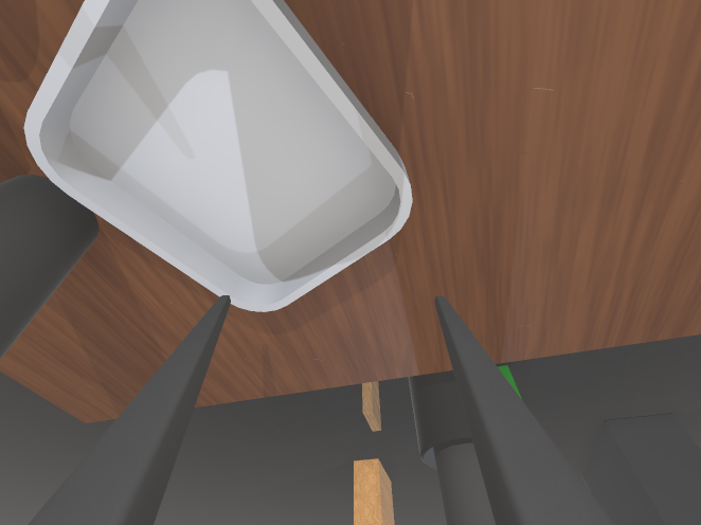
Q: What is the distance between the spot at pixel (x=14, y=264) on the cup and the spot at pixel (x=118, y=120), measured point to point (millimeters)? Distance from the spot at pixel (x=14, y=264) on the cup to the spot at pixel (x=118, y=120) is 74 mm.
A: 74
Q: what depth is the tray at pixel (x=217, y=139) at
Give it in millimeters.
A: 153
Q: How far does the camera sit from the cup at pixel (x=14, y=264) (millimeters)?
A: 133
